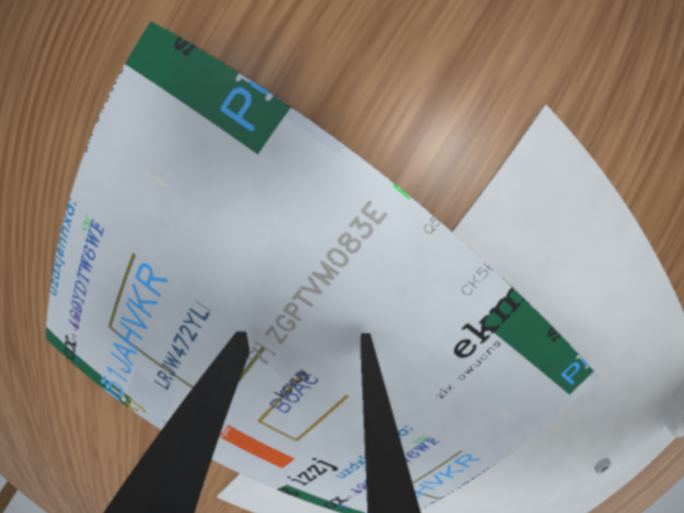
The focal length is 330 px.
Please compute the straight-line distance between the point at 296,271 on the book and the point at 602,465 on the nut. 27.8 centimetres
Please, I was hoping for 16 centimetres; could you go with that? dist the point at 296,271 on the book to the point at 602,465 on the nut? 27.8 centimetres
